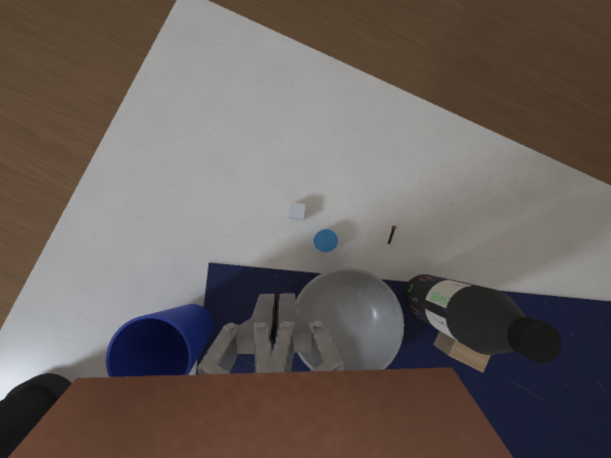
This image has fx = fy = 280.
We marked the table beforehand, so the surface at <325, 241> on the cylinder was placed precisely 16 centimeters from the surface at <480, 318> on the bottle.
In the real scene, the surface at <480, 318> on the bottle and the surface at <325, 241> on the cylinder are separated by 16 centimeters, point to point.
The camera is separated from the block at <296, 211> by 32 centimeters.
